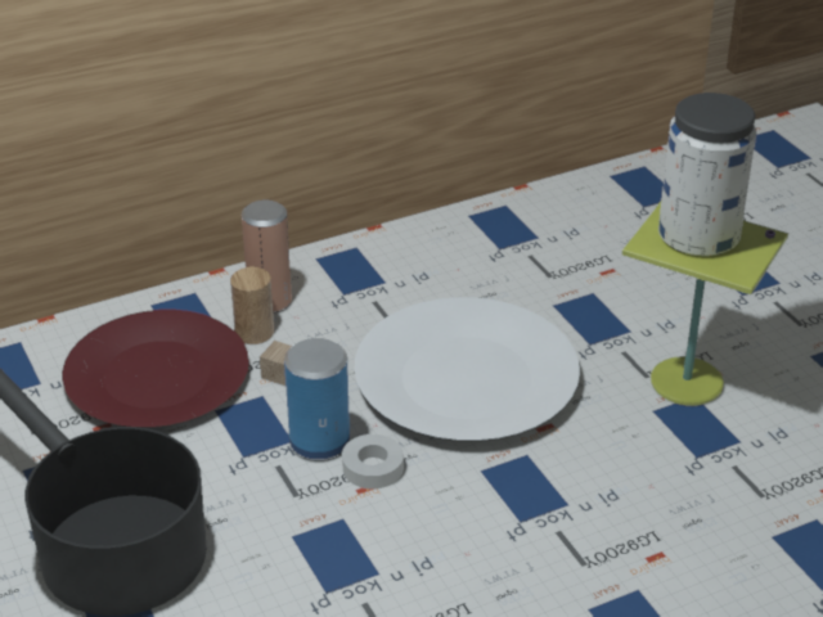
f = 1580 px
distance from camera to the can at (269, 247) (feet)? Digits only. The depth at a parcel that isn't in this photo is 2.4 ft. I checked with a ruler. 6
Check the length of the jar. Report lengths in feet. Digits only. 0.6
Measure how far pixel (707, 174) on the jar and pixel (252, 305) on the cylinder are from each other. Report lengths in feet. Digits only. 1.8
